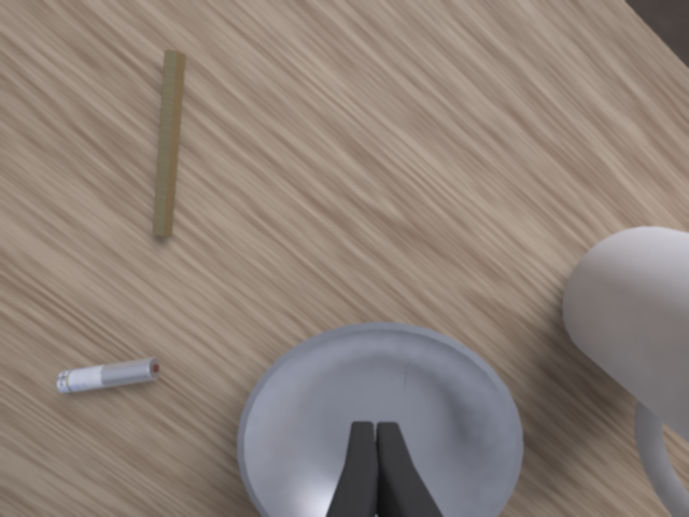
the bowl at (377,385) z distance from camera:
8 inches
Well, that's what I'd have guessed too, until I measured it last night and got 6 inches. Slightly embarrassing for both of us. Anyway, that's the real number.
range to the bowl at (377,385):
6 inches
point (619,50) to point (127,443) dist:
8 inches
